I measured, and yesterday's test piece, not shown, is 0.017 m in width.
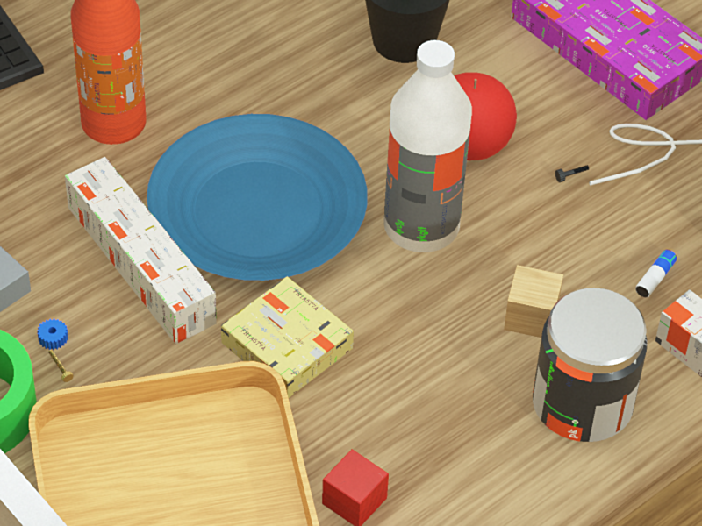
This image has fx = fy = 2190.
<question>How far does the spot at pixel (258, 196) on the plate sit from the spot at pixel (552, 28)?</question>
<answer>0.34 m</answer>
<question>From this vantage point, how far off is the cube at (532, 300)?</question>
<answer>1.85 m</answer>
